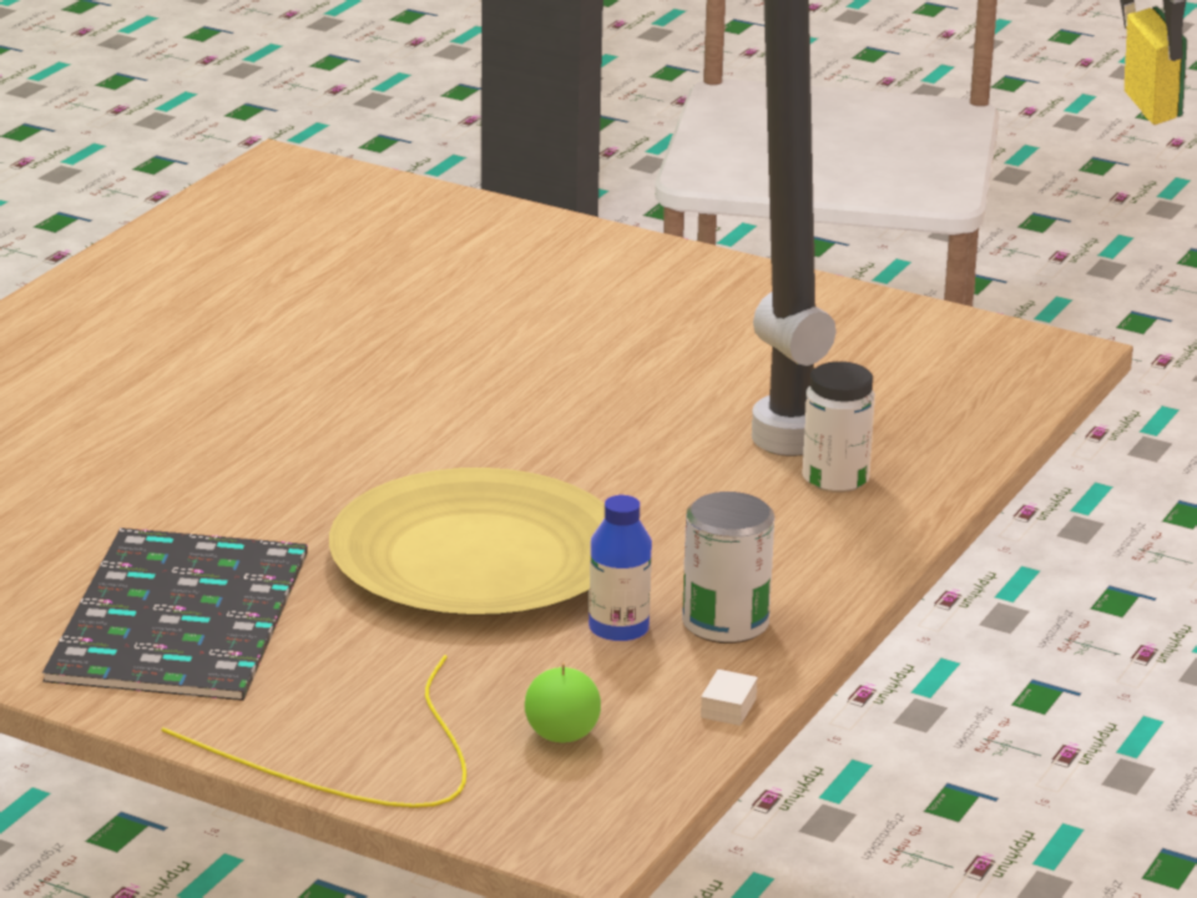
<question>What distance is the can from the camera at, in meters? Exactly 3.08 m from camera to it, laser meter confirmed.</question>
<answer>3.08 m.</answer>
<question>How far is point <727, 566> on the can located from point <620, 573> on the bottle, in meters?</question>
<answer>About 0.1 m.</answer>
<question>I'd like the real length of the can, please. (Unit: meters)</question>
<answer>About 0.14 m.</answer>
